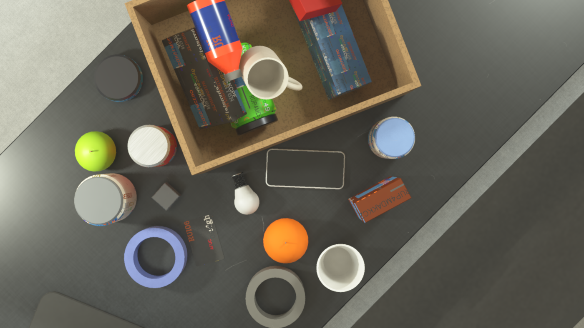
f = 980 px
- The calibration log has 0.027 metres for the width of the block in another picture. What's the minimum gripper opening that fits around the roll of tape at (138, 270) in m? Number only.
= 0.1
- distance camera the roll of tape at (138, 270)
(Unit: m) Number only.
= 1.8
